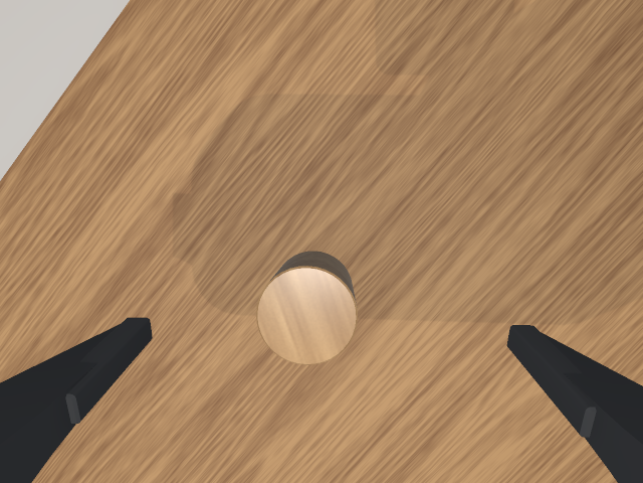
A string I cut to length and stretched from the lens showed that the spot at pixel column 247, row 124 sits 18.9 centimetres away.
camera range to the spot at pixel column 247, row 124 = 18.9 centimetres
